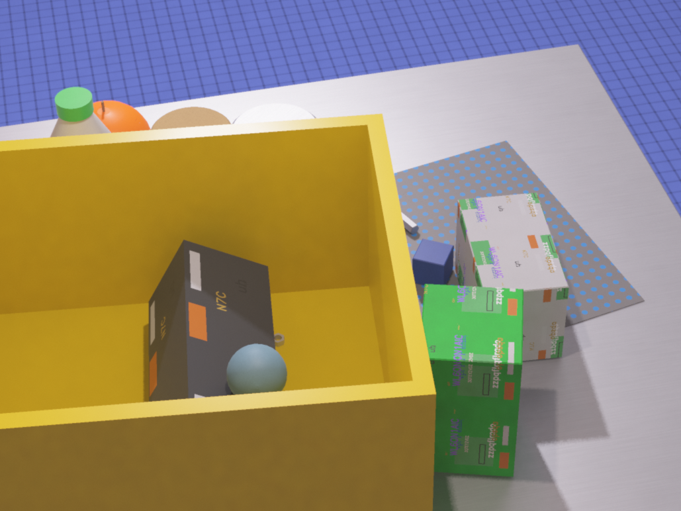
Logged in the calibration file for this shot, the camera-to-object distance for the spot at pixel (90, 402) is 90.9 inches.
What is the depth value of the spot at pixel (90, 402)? 90.9 inches
